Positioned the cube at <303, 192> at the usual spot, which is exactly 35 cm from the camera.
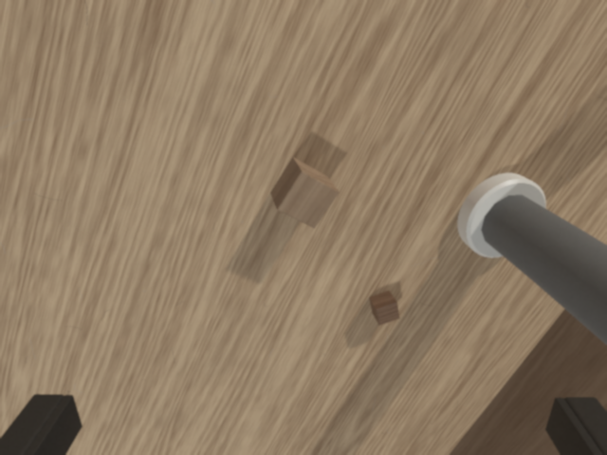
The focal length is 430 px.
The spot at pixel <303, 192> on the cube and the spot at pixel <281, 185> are 3 cm apart.
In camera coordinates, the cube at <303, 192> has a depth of 35 cm.
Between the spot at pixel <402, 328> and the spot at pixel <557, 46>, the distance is 32 cm.
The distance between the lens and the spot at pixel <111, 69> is 31 cm.
